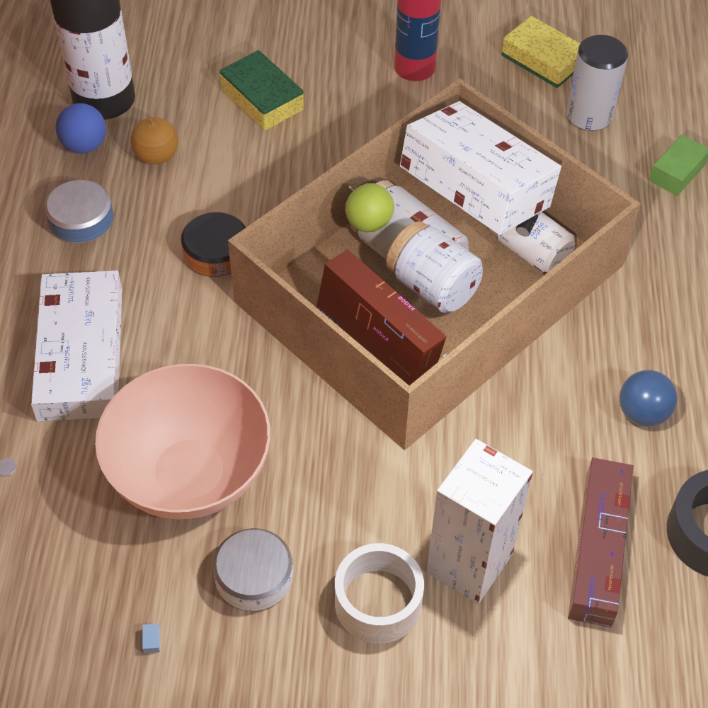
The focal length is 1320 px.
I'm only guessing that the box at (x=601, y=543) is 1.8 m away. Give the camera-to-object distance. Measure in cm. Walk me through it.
Real size ~ 18.7 cm
Edge pixels: (591, 623), (612, 461)
Size in pixels = sqrt((612 - 591)**2 + (623 - 461)**2) = 163 px
Distance = focal length * real size / size in pixels = 1320 * 18.7 / 163 = 151.4 cm
